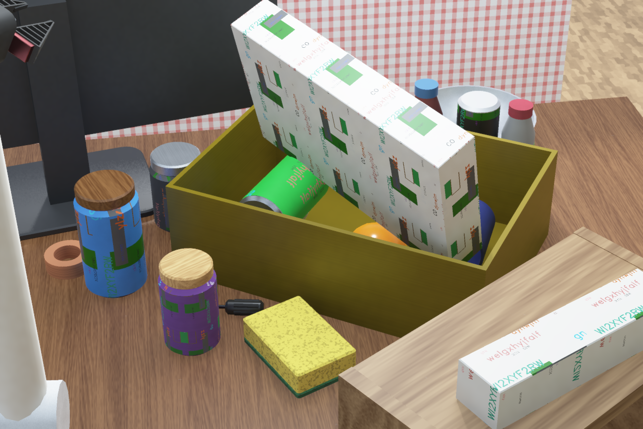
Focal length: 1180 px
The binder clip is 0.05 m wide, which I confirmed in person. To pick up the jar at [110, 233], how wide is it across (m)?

0.07 m

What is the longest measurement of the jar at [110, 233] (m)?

0.15 m

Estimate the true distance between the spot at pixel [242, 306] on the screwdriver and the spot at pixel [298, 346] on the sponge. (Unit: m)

0.11 m

